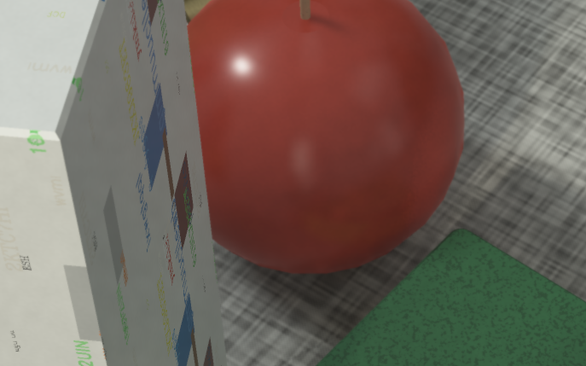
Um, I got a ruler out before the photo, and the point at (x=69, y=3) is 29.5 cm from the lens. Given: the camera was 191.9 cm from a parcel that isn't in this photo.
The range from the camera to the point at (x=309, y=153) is 50.1 cm.
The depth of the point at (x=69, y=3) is 29.5 cm.
